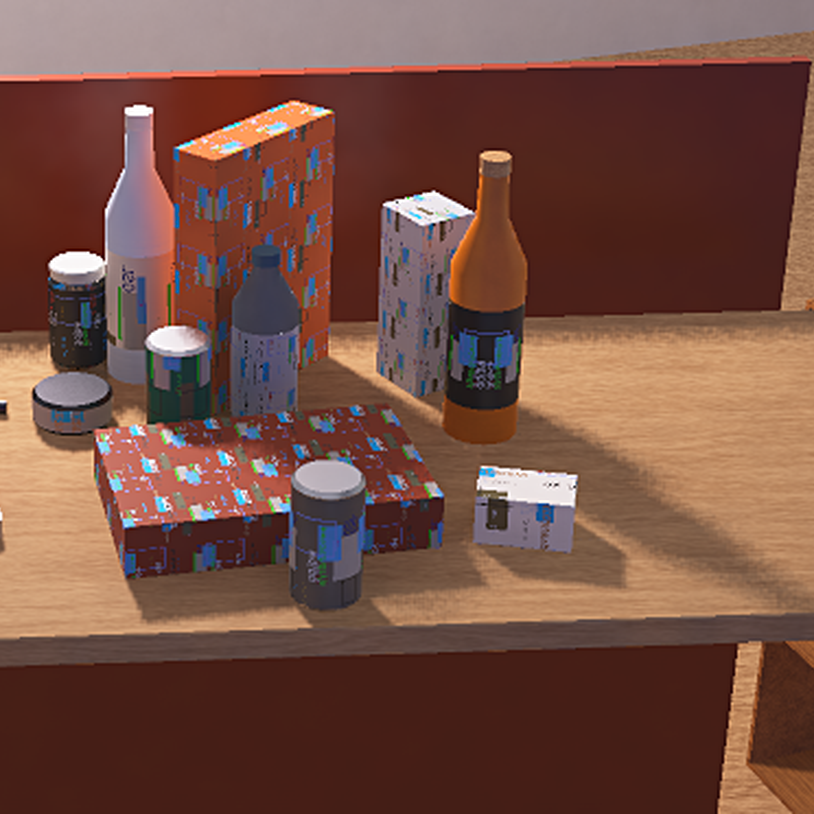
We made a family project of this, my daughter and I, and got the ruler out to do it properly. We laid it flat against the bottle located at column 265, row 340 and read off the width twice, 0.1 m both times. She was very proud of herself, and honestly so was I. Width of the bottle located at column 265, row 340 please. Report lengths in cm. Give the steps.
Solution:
Real span ≈ 10.0 cm (as stated)
So the width is 10.0 cm.
